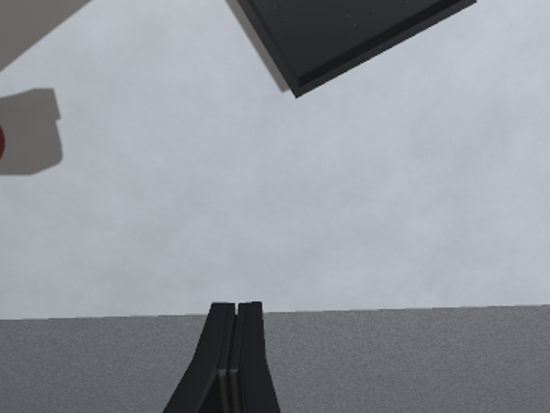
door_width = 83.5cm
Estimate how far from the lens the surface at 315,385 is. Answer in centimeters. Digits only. 203.1
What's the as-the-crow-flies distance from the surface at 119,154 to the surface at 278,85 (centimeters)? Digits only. 14.9
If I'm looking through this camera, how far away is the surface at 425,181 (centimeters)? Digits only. 49.7
